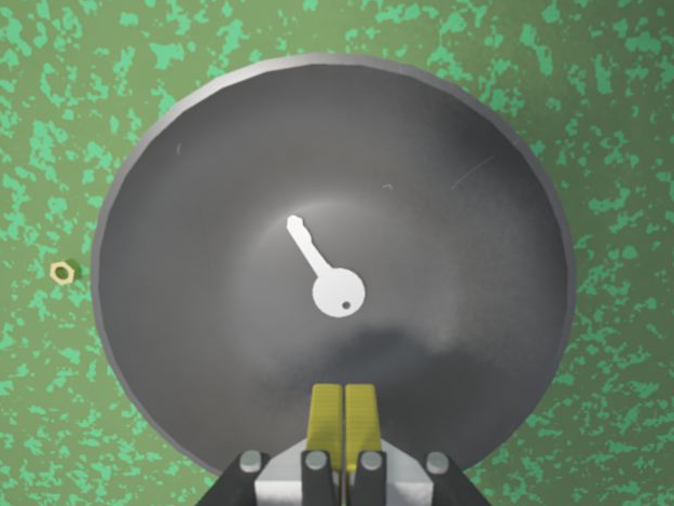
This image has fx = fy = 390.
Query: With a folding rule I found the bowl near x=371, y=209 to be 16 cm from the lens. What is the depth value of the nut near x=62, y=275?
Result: 17.3 cm.
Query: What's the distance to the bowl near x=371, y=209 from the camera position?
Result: 16 cm.
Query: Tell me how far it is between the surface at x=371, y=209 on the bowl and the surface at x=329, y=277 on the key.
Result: 3.4 cm.
